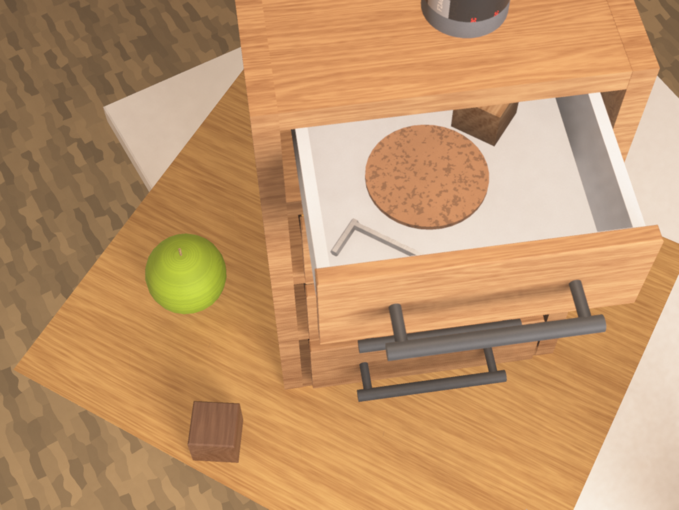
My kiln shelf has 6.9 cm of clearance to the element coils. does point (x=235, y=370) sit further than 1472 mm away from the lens no
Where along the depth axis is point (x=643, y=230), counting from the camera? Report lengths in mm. The depth is 648 mm.
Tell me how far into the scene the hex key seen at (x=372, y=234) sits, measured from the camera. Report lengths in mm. Estimated at 733 mm.
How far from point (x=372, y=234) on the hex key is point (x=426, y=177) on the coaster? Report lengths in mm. Close to 62 mm.
